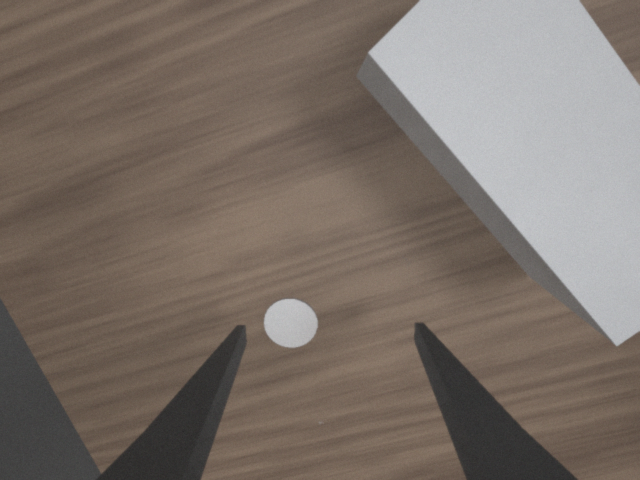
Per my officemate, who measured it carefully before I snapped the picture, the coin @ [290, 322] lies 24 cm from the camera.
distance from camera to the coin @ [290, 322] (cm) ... 24
